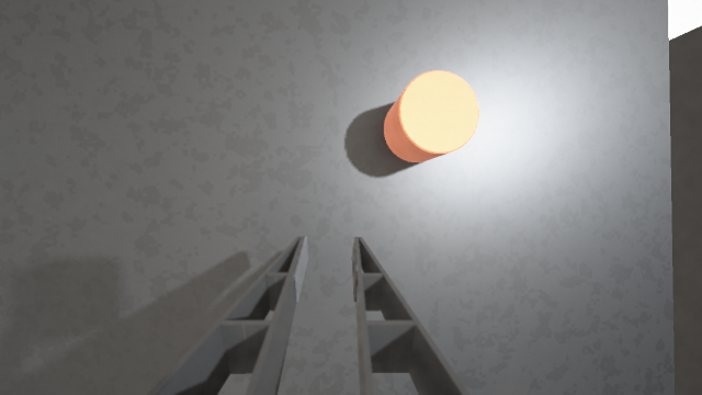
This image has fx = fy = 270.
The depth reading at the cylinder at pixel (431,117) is 15.2 cm.
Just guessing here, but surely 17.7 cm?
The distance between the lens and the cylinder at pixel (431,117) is 15.2 cm.
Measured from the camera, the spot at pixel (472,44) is 19.8 cm away.
